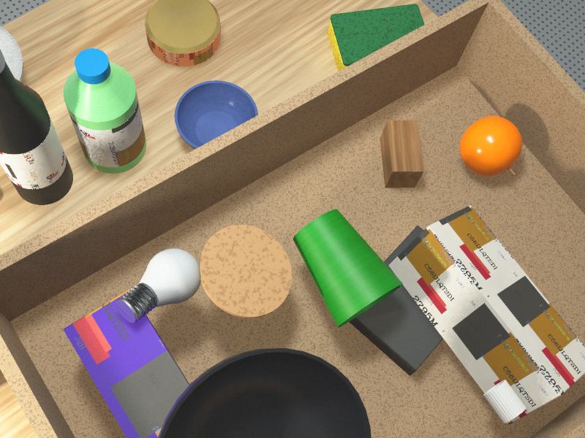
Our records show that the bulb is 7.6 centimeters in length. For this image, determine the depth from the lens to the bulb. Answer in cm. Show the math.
True size ≈ 7.6 cm (from the question)
Edge pixels: (116, 300), (198, 265)
Size in pixels = √((198 − 116)² + (300 − 265)²) = 89 px
Focal length ≈ 740 px
Distance from the camera = focal length × true size ÷ size in pixels = 740 × 7.6 ÷ 89 = 63.2 cm
